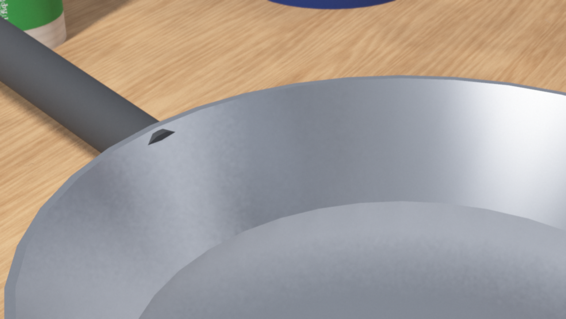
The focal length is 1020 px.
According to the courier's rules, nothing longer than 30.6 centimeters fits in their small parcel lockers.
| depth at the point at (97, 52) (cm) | 54.1 |
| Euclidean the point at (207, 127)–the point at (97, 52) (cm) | 18.5 |
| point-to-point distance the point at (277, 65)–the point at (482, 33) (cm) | 11.7 |
